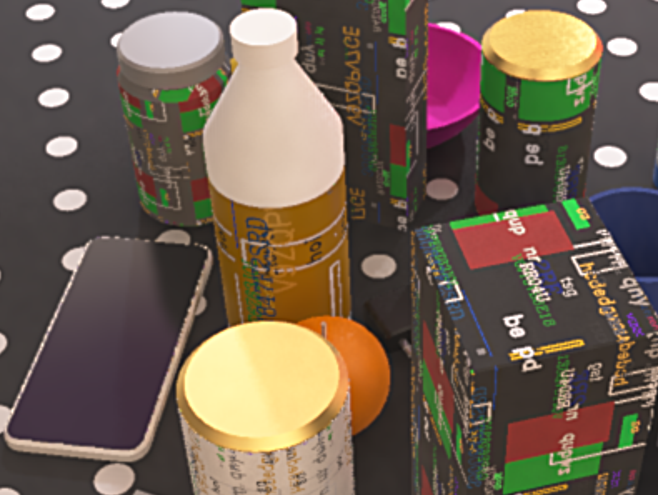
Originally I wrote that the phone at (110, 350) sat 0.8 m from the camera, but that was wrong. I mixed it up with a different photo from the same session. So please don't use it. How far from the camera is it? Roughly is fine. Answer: approx. 0.71 m
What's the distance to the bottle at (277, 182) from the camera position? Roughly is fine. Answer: approx. 0.61 m
